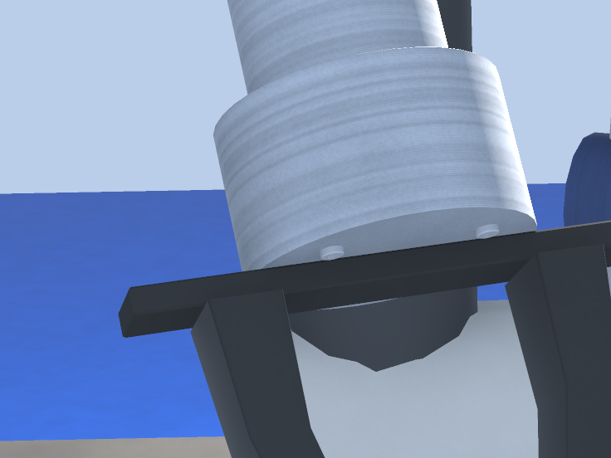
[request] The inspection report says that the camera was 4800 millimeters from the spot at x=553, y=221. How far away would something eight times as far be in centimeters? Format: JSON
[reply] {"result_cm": 3840}
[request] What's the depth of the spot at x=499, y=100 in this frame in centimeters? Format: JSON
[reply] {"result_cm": 42.2}
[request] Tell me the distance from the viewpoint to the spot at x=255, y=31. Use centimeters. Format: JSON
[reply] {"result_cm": 42.8}
